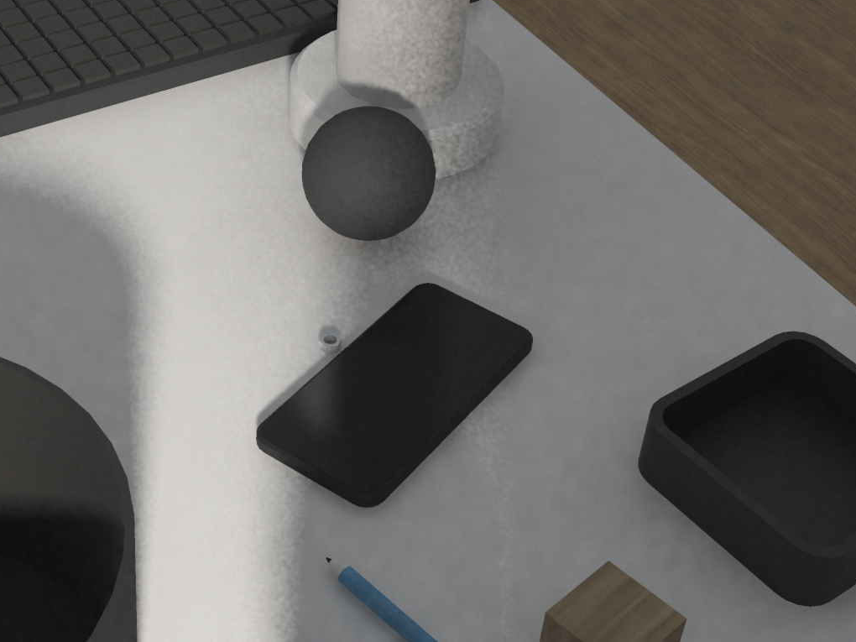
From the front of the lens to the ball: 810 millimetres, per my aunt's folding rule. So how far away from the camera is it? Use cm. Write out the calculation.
Depth ≈ 81.0 cm (as stated)
Answer: 81.0 cm
